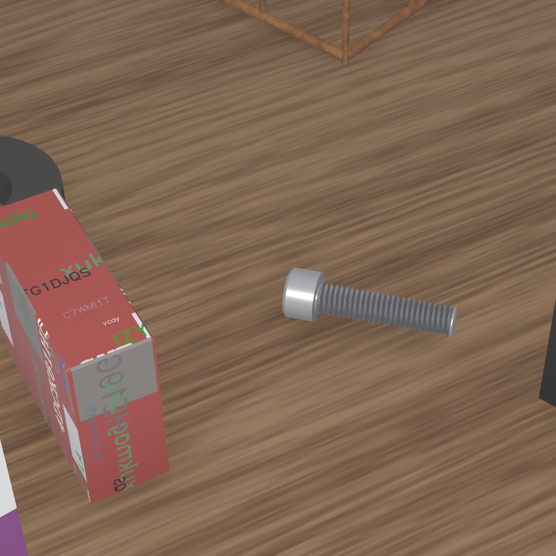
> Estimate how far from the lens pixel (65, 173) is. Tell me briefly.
Roughly 594mm.
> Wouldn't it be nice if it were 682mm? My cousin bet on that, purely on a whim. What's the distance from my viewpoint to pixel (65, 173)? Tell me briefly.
Estimated at 594mm.
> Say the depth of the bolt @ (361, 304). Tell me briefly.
519mm.
